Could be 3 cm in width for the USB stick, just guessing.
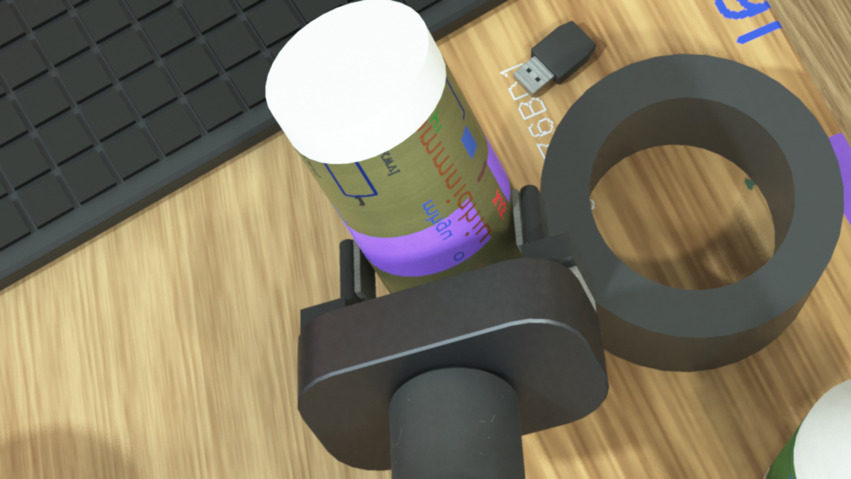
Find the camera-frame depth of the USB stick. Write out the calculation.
Physical size ~ 1.9 cm
Edge pixels: (539, 42), (568, 77)
Size in the image = sqrt((568 - 539)**2 + (77 - 42)**2) = 45 px
Focal length ~ 1910 px
Distance from the camera = focal length * physical size / size in the image = 1910 * 1.9 / 45 = 80.6 cm
